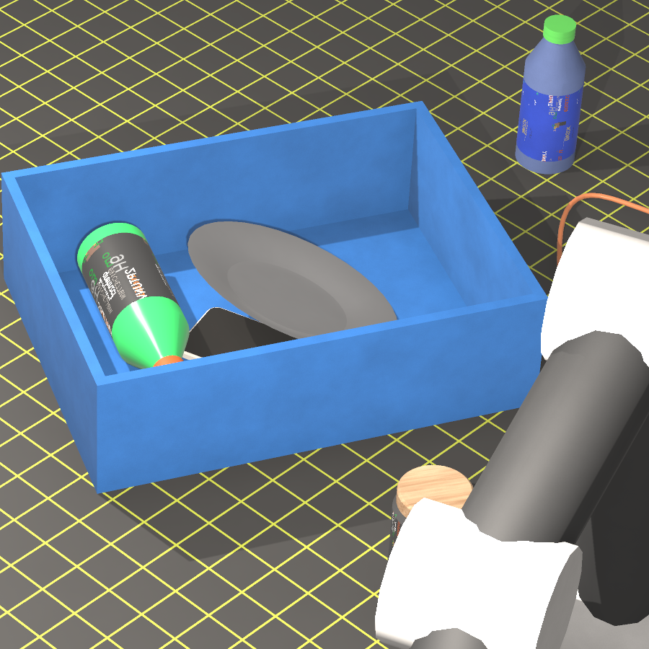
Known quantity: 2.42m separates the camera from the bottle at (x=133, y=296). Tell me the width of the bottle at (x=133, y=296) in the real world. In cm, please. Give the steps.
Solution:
Distance = 242.0 cm (as stated)
Opposite edges: (101, 313), (167, 282)
Span in the image = √((167 − 101)² + (313 − 282)²) = 73 px
Focal length ≈ 3060 px
True span = distance × span in the image / focal length = 242.0 × 73 / 3060 = 5.8 cm
